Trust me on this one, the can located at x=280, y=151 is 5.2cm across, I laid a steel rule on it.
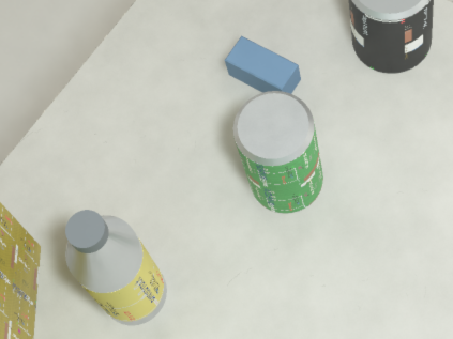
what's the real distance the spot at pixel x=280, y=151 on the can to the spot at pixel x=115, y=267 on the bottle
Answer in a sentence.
A string stretched from the spot at pixel x=280, y=151 on the can to the spot at pixel x=115, y=267 on the bottle would measure 13.2cm.

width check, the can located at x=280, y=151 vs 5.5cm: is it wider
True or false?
False.

